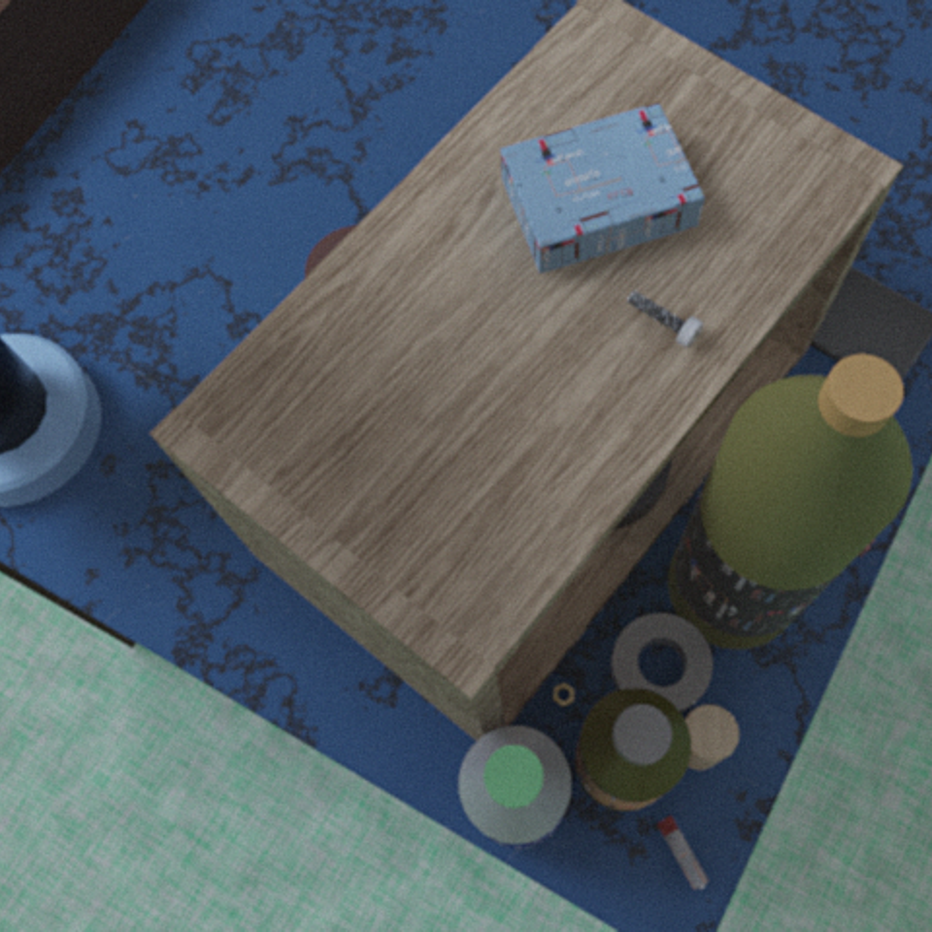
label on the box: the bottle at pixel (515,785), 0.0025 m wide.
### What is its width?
That 0.0025 m doesn't fit this picture. I'd estimate 0.061 m.

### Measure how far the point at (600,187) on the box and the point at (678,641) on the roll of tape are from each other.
Estimated: 0.3 m.

